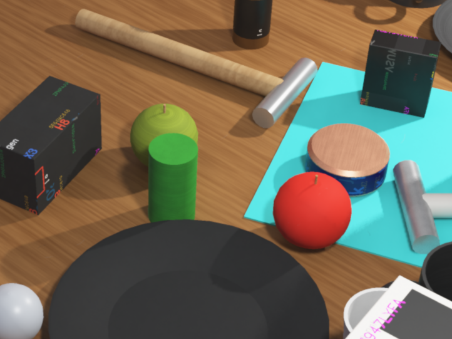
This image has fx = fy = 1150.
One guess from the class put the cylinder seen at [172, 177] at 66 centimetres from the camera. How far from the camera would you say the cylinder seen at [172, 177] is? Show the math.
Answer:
True span ≈ 8.6 cm
Endpoints: (173, 133), (173, 219)
Apparent span = 219 - 133 = 86 px
Depth = focal length × true span / apparent span = 1150 × 8.6 / 86 = 115.0 cm
